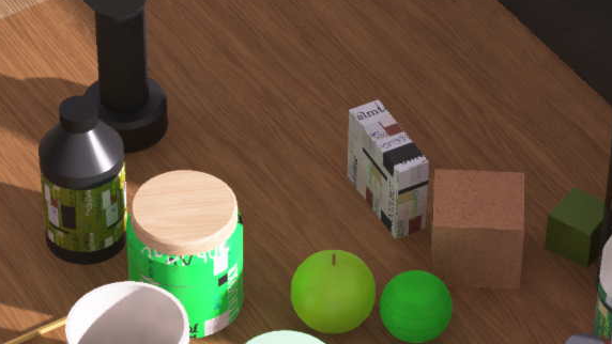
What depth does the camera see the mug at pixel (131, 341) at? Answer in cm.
The camera is 213 cm from the mug at pixel (131, 341).

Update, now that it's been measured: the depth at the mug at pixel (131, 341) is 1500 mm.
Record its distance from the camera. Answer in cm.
That's given as 150 cm.

